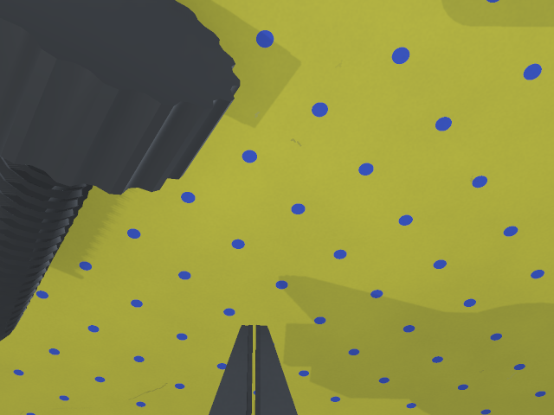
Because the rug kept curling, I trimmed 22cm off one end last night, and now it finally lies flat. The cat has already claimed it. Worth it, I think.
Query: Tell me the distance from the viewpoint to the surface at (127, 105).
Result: About 7cm
